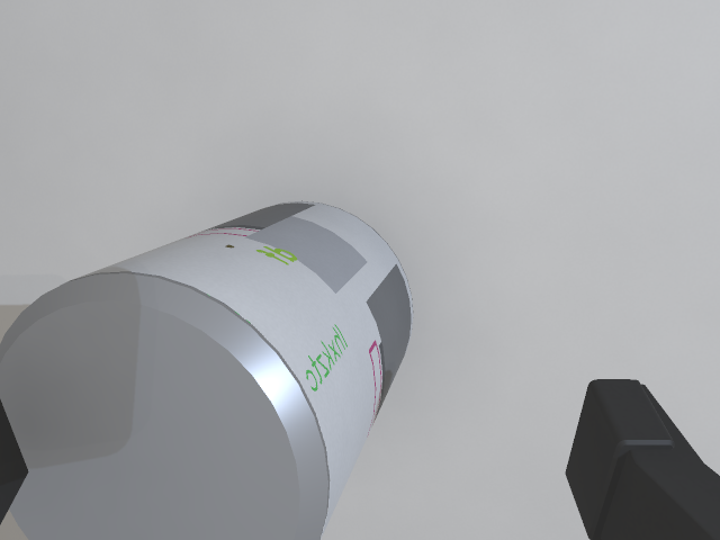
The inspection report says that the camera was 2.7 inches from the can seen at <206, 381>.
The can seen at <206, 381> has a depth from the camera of 2.7 inches.
